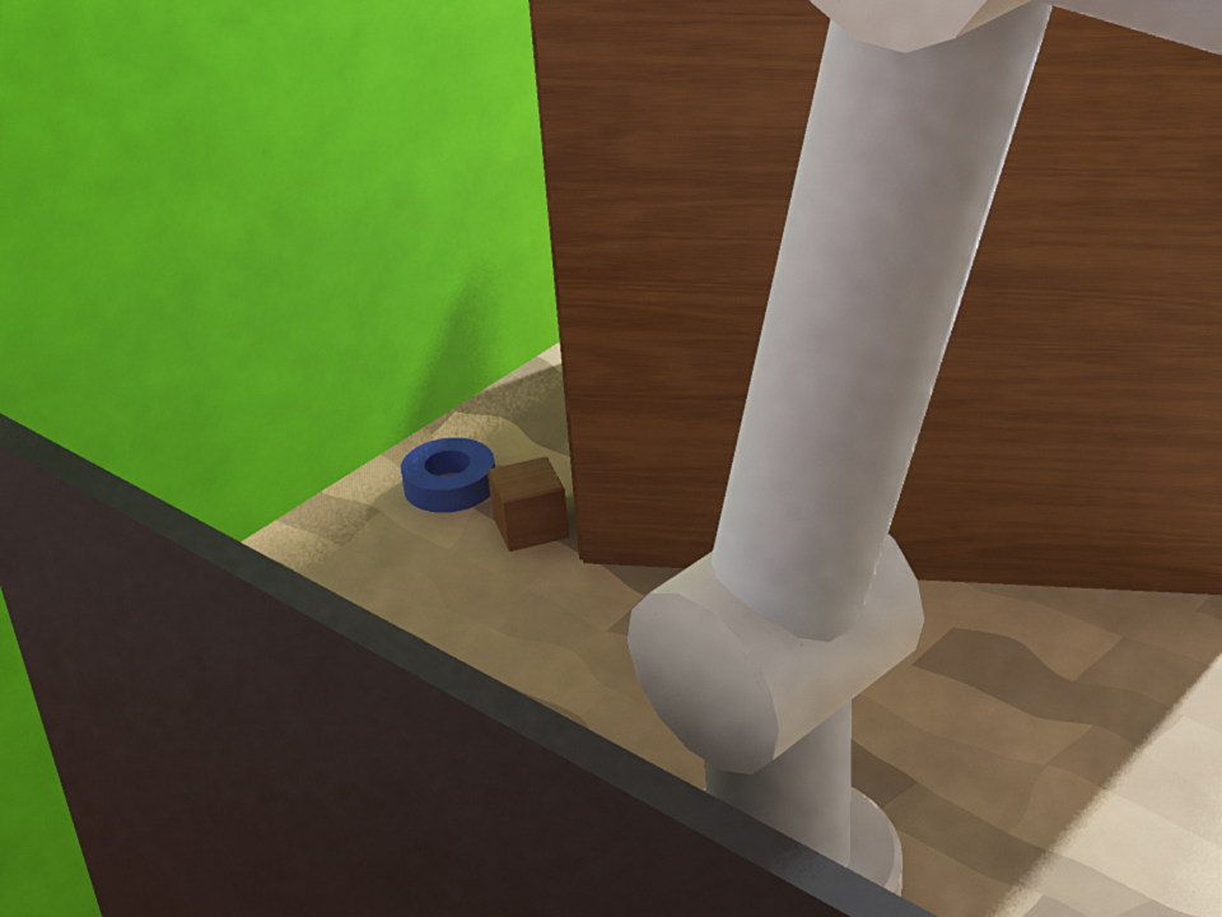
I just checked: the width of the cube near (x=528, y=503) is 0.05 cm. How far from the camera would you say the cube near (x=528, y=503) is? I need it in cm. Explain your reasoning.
0.05 cm can't be right, so I'll go by the picture.
Physical size ≈ 4.8 cm
Edge pixels: (493, 511), (563, 495)
Size in pixels = sqrt((563 - 493)^2 + (511 - 495)^2) = 72 px
Focal length ≈ 1880 px
Depth = focal length * physical size / size in pixels = 1880 * 4.8 / 72 = 125.3 cm
